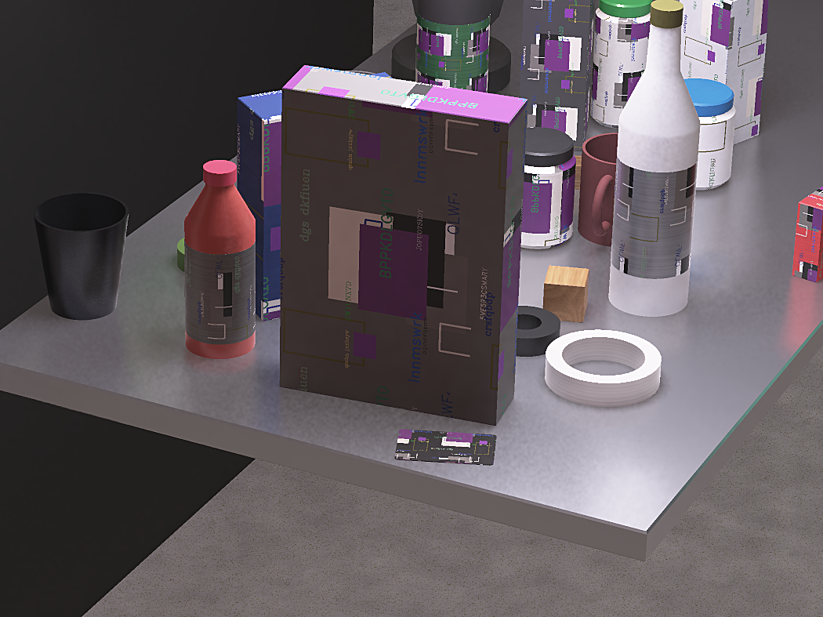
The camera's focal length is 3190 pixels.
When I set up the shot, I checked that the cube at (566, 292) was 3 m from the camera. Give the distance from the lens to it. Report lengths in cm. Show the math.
Distance from the camera: about 300.0 cm, as given
There's nothing to calculate: the depth is 300.0 cm.
